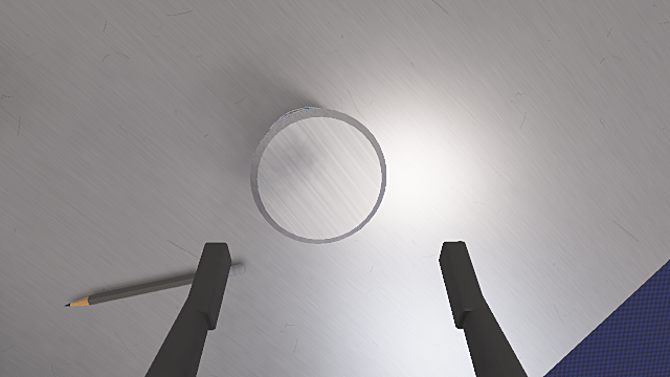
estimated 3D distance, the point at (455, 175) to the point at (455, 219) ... 3.9 centimetres
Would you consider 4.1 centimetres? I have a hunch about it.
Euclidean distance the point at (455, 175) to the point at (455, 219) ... 3.9 centimetres
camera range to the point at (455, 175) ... 33.6 centimetres
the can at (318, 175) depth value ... 21.1 centimetres
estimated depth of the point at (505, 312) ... 36.9 centimetres
